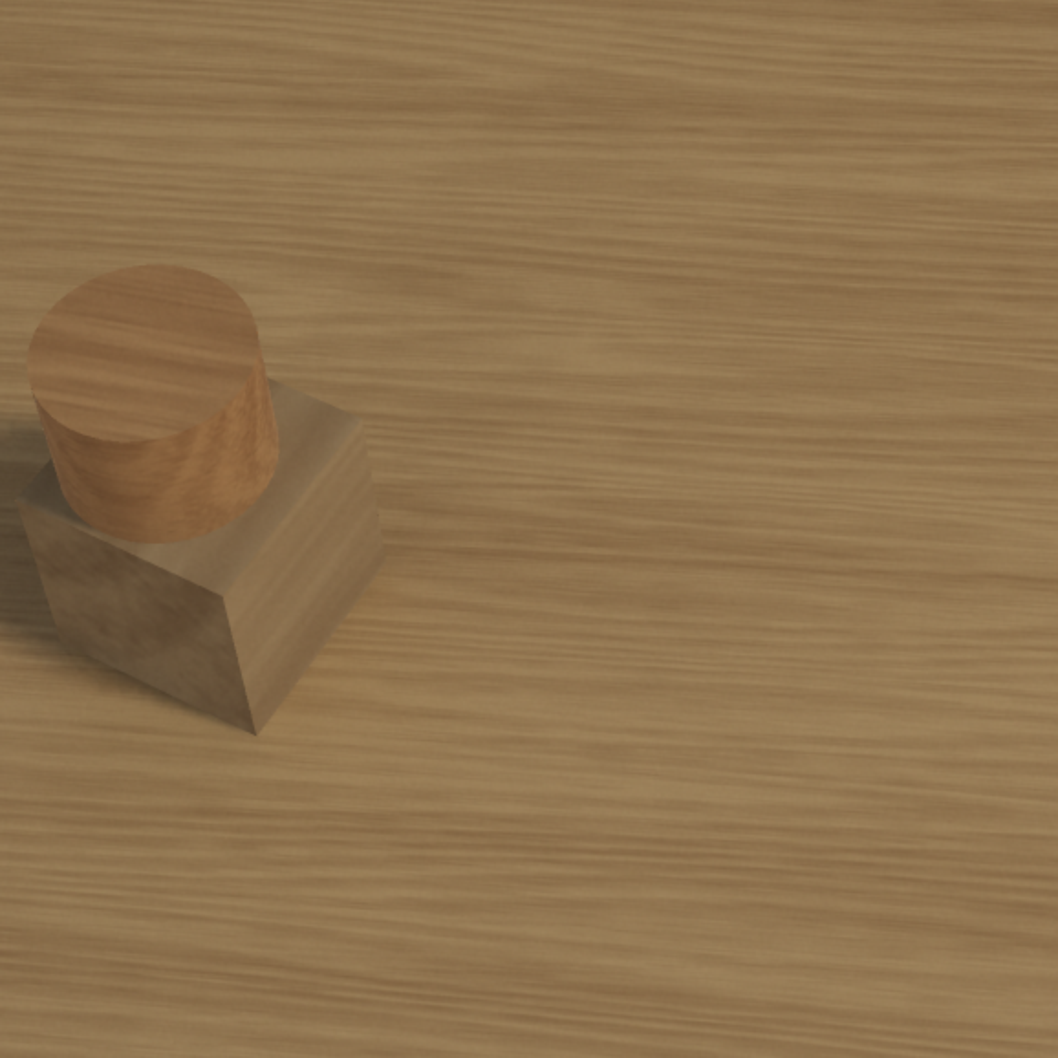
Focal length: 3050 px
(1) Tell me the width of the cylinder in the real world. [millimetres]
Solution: 29 millimetres.
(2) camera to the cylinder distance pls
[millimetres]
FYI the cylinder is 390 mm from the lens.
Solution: 390 millimetres.
